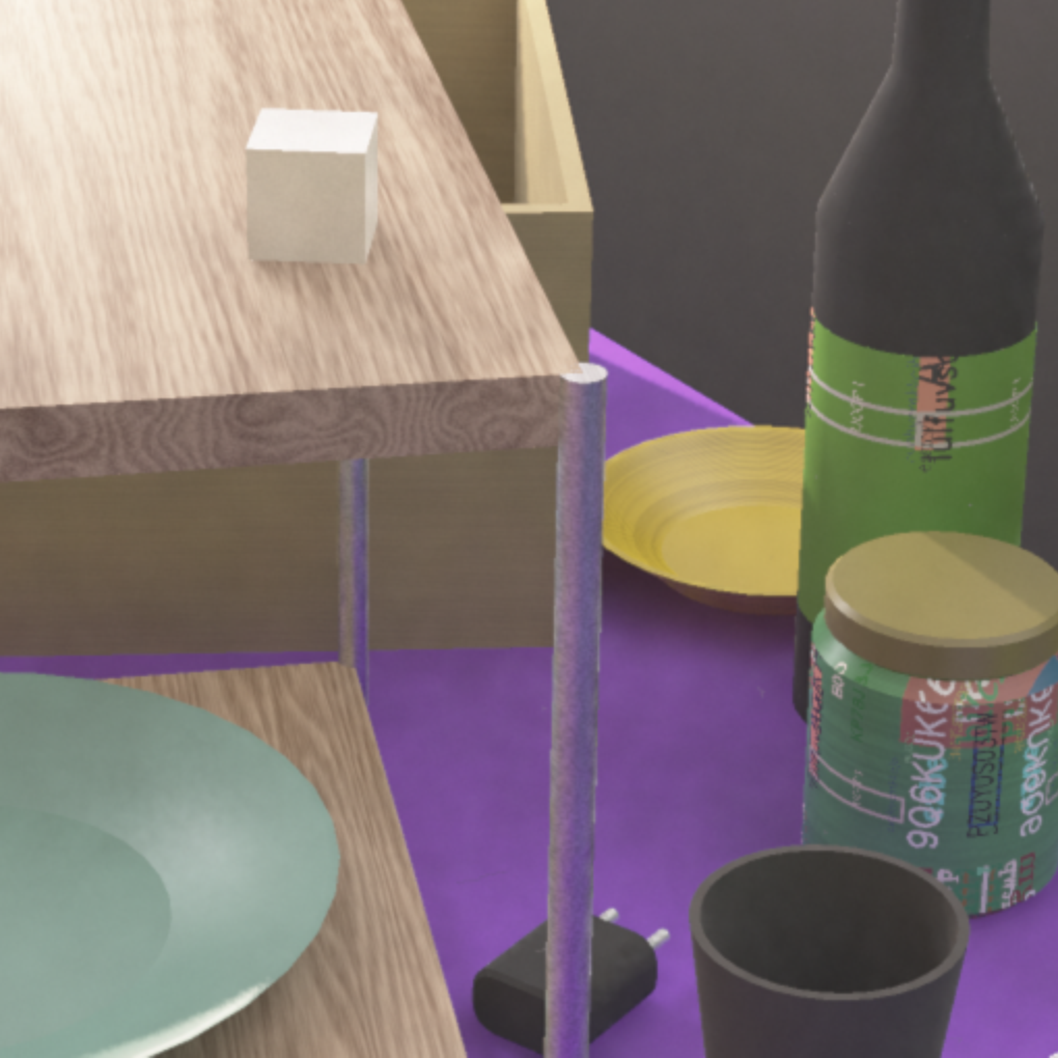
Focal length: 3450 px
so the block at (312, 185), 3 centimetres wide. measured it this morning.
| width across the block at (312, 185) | 3 centimetres |
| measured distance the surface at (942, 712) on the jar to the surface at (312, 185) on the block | 33.7 centimetres |
